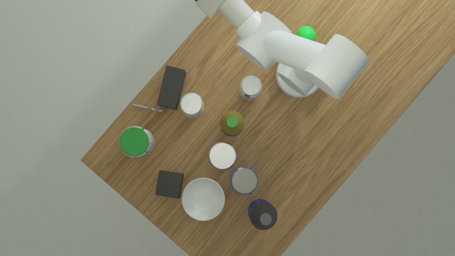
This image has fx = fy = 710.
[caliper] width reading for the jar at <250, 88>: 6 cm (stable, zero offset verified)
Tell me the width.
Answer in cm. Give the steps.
Actual span ≈ 6.0 cm (from the question)
There's nothing to calculate: the width is 6.0 cm.
